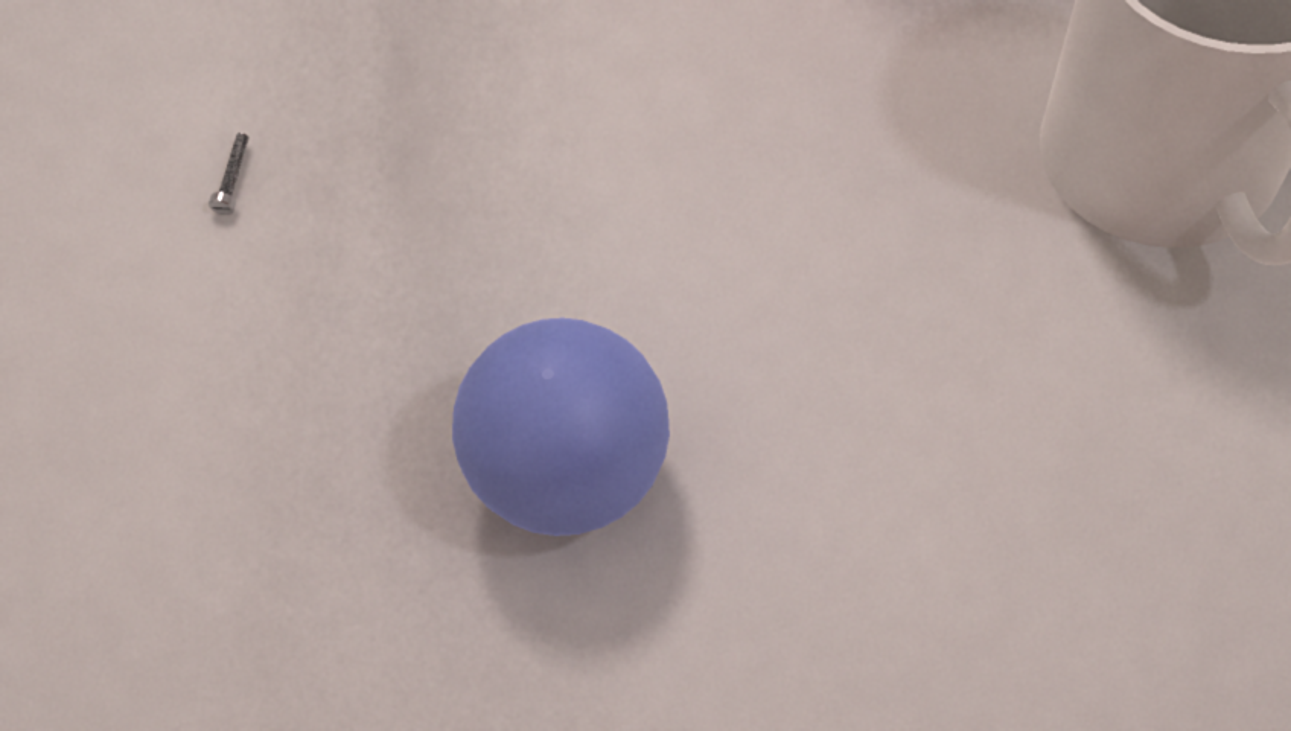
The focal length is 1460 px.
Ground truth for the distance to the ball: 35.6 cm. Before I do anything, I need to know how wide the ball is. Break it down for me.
Distance = 35.6 cm, as given
Endpoints: (452, 427), (669, 427)
Size in pixels = 669 − 452 = 217 px
Actual size = distance × size in pixels ÷ focal length = 35.6 × 217 ÷ 1460 = 5.3 cm
